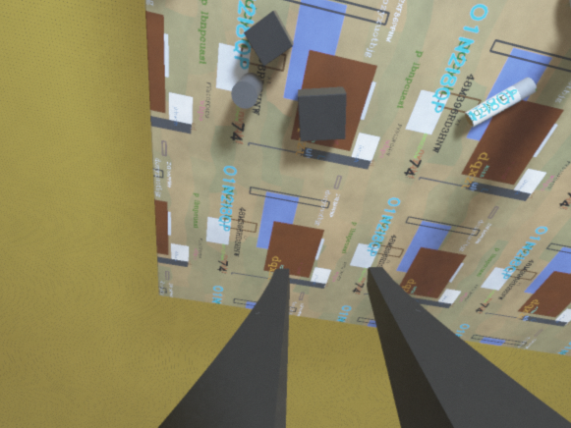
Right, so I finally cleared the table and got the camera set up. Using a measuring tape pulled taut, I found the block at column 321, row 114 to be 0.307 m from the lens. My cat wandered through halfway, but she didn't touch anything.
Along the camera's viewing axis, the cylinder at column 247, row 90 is 0.283 m out.
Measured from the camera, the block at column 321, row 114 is 0.307 m away.
